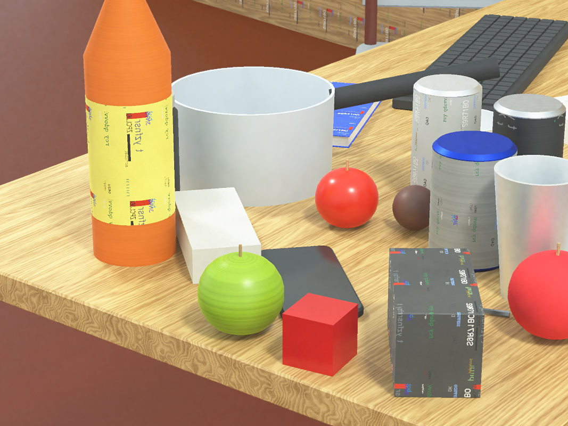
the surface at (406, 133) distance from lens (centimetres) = 170
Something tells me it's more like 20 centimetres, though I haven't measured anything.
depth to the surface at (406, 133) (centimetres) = 170
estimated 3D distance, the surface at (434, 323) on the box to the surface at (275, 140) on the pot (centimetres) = 41
